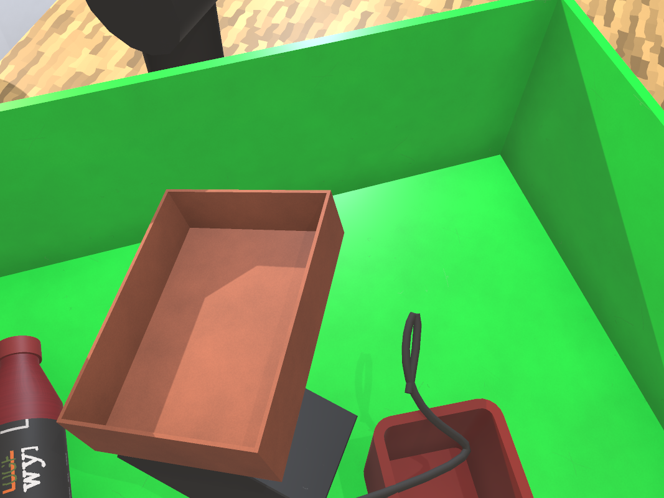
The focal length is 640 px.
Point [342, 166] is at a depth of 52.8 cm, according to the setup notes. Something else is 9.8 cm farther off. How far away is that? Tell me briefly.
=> Going by the figure you gave, it's 62.6 cm.
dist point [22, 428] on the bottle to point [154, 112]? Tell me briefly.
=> The straight-line distance between point [22, 428] on the bottle and point [154, 112] is 21.7 cm.
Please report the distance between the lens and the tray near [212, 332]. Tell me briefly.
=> The tray near [212, 332] has a depth from the camera of 37.3 cm.
